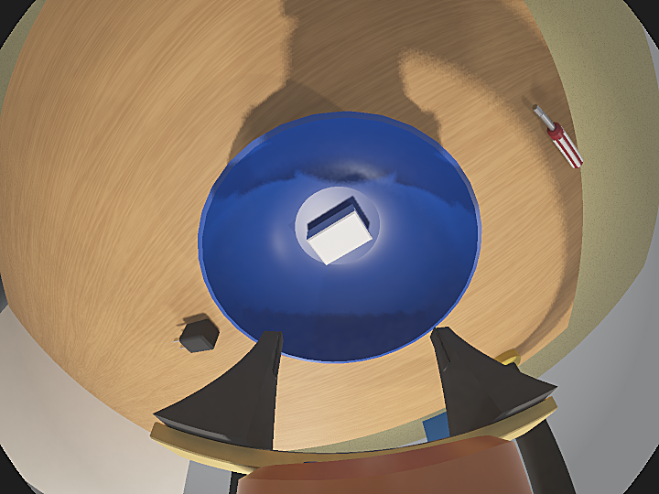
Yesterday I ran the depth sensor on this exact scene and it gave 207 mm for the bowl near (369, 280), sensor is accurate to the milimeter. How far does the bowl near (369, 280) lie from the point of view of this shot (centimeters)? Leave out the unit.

20.7

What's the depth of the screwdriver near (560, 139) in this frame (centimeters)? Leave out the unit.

13.8

